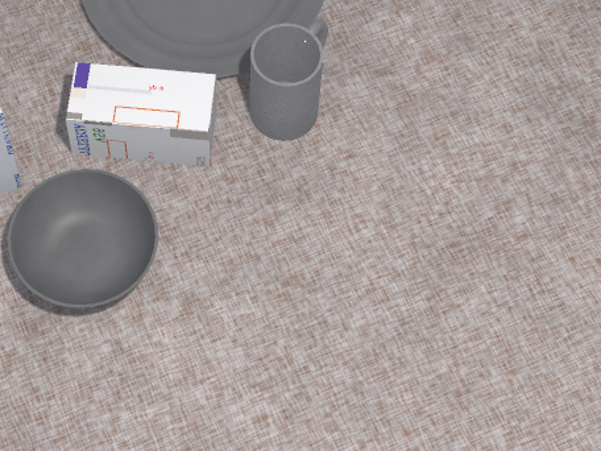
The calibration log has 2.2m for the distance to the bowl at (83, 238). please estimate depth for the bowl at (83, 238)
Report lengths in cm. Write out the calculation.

Distance: about 220.0 cm, as given
Answer: 220.0 cm
